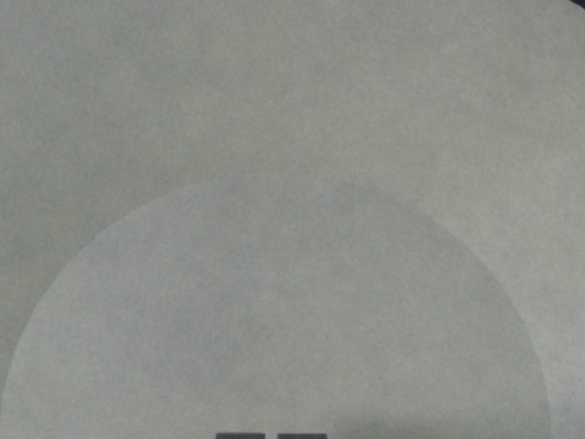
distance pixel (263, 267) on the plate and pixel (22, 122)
5.7 centimeters
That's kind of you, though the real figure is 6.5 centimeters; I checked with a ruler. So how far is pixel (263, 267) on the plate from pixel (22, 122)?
6.5 centimeters
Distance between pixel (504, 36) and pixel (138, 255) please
9.7 centimeters
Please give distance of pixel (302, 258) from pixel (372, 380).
3.5 centimeters
